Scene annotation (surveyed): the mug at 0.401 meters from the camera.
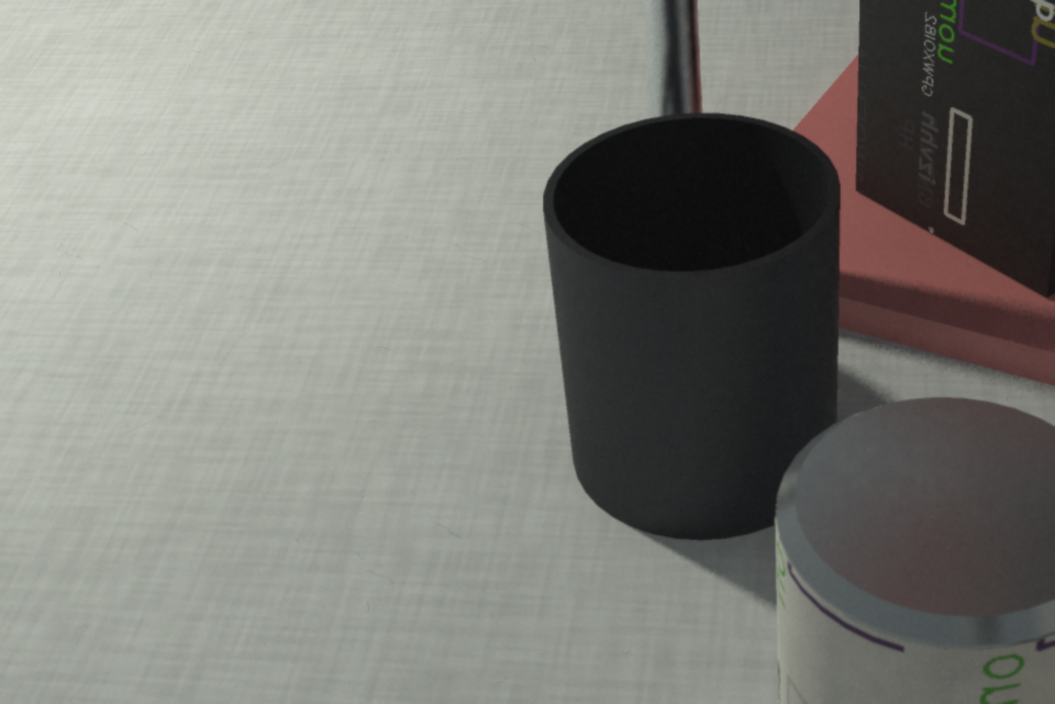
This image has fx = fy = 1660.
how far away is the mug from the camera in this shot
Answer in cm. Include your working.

Distance from the camera ≈ 40.1 cm (as stated)
Answer: 40.1 cm
